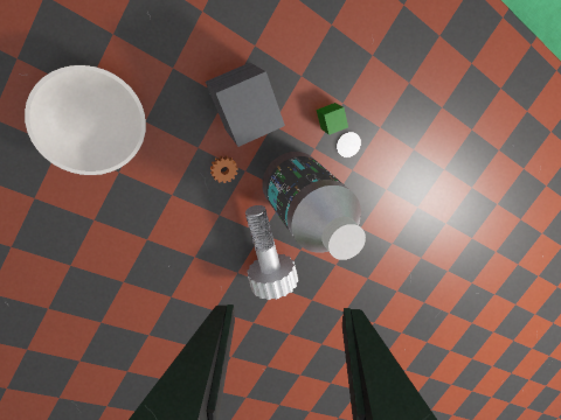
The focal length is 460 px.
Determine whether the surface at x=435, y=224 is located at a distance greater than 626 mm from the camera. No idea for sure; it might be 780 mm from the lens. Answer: No.
